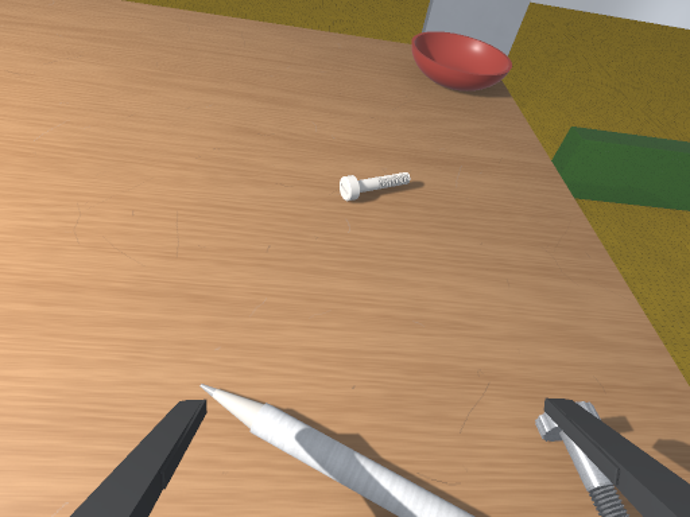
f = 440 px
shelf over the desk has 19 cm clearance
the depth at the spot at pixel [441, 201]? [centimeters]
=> 29.4 cm
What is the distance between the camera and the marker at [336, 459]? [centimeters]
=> 15.8 cm
